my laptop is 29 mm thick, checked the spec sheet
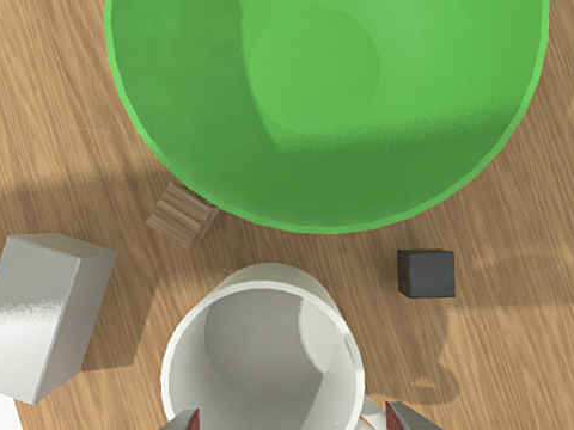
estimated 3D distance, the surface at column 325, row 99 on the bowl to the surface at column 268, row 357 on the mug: 152 mm
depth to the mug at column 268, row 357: 246 mm
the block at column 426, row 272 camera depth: 226 mm
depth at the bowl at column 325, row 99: 248 mm
